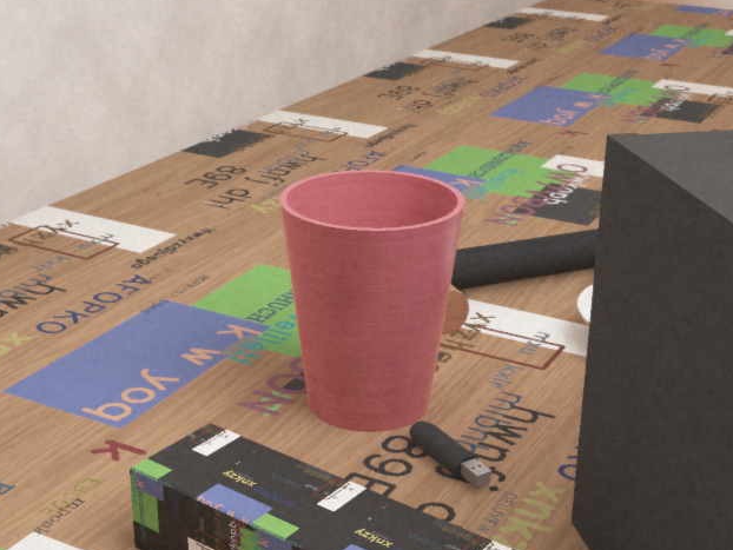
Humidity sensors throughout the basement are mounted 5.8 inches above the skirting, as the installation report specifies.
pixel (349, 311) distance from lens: 21.8 inches
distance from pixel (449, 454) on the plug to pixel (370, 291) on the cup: 3.2 inches
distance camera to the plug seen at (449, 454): 21.5 inches
